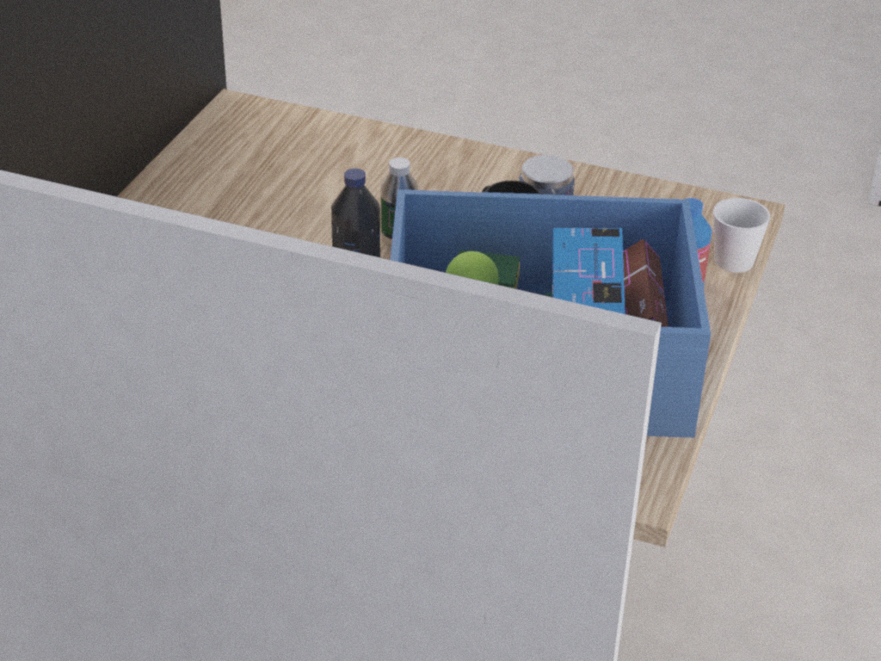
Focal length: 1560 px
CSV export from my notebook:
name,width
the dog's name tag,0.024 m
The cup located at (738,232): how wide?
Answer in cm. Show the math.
Distance: about 226.0 cm
Endpoints: (714, 235), (763, 235)
Apparent size = 763 - 714 = 49 px
Real size = distance * apparent size / focal length = 226.0 * 49 / 1560 = 7.1 cm
